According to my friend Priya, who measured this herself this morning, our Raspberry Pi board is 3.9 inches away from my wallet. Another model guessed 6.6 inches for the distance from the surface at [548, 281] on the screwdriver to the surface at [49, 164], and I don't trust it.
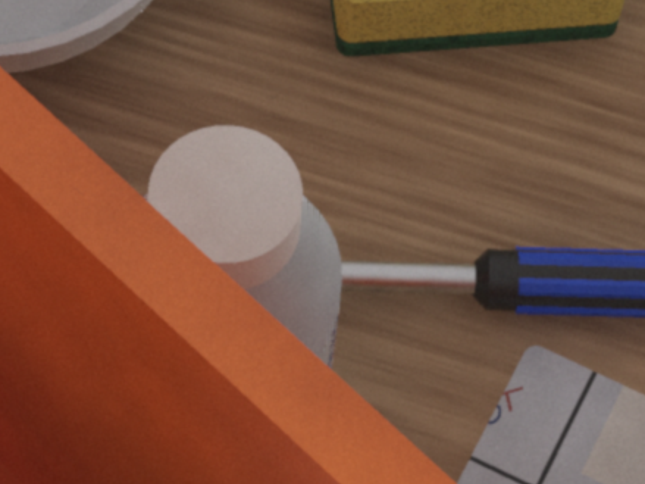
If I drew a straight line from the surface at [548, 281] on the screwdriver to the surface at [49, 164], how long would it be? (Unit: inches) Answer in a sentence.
The distance is about 7.7 inches.
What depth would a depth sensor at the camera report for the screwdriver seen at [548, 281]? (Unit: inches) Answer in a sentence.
It's roughly 23.7 inches from the lens.
